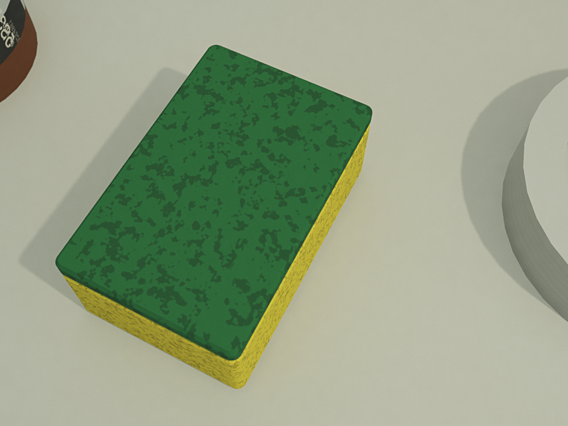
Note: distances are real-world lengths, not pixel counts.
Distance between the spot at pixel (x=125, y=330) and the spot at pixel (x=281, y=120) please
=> roughly 8 centimeters
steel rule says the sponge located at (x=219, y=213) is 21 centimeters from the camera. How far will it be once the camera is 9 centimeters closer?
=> 12 centimeters
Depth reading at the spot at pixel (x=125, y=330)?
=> roughly 23 centimeters
